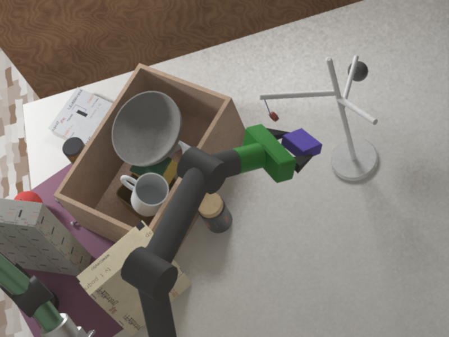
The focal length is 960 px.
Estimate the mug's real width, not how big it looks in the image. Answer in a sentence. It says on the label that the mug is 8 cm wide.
The physical width of the mug comes out to 8 cm.

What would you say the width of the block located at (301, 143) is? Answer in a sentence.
The width across the block located at (301, 143) works out to 6 cm.

